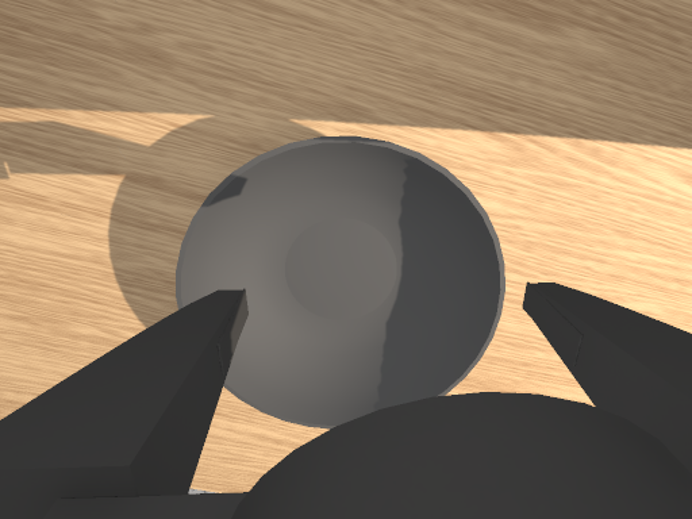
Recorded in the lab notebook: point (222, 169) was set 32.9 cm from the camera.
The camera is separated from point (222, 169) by 32.9 cm.
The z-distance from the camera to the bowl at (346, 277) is 36.5 cm.
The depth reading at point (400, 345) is 37.5 cm.
